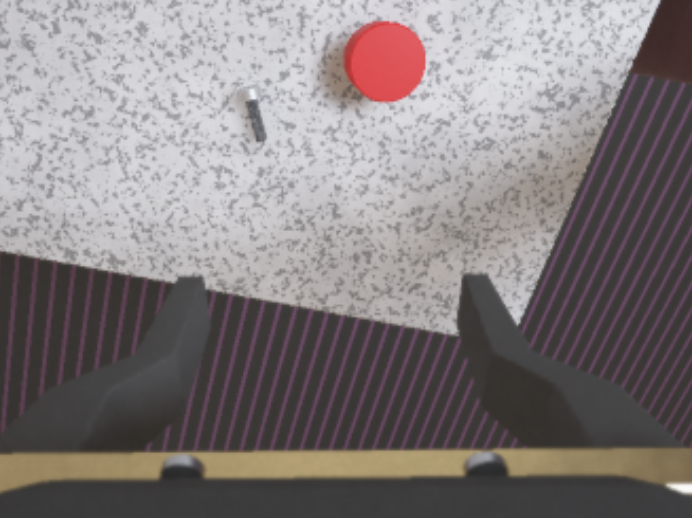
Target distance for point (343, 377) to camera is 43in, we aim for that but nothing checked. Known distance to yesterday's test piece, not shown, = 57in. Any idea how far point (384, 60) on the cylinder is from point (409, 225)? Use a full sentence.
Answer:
Taking depth into account, point (384, 60) on the cylinder and point (409, 225) are 4.9in apart.
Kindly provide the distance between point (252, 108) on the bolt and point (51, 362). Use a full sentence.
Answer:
Between point (252, 108) on the bolt and point (51, 362), the distance is 44.8in.
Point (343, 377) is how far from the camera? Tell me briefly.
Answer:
Point (343, 377) sits 53.7in from the camera.
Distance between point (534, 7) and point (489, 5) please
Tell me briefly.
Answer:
Measured in 3D, the distance from point (534, 7) to point (489, 5) is 1.2in.
